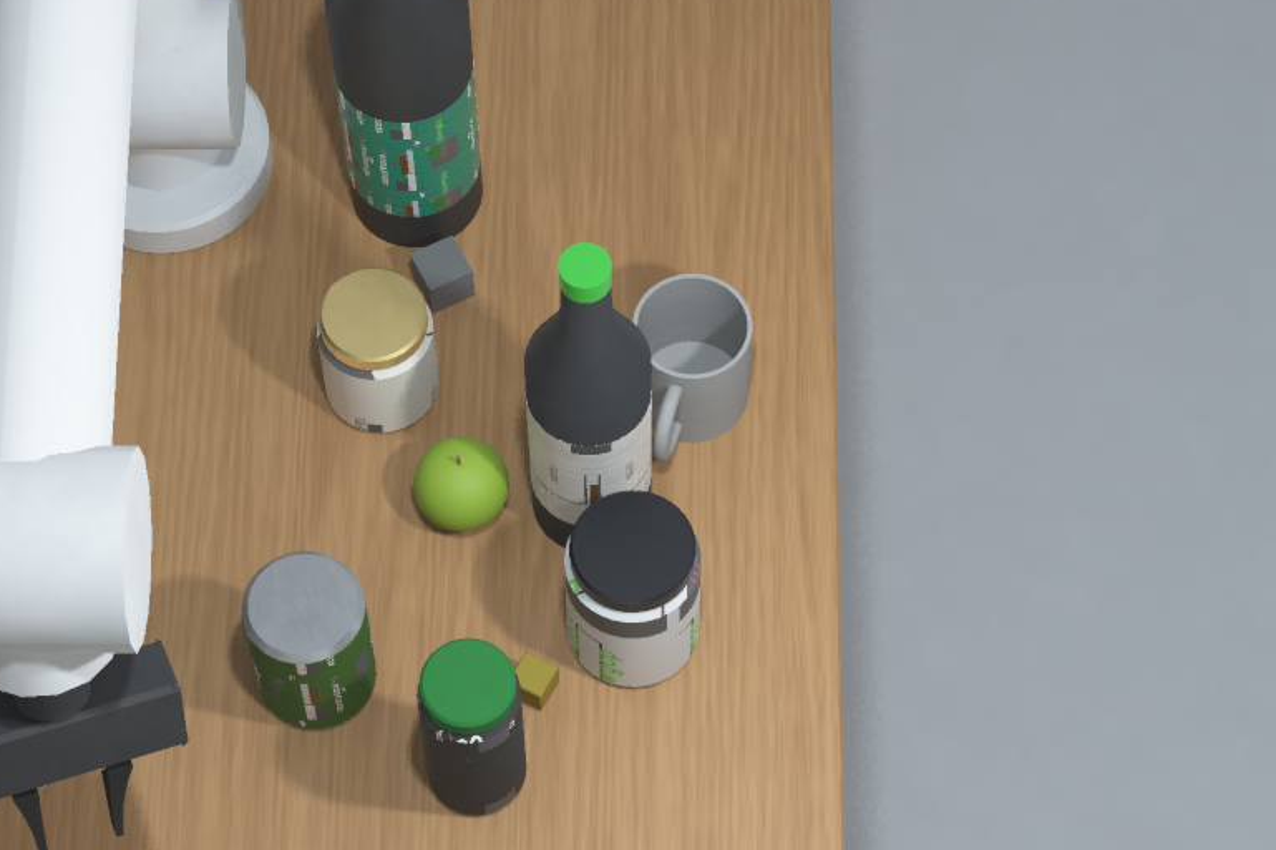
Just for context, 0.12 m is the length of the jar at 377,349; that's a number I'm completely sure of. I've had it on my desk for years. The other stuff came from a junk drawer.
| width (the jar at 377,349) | 0.08 m |
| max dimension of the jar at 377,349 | 0.12 m |
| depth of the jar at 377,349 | 2.48 m |
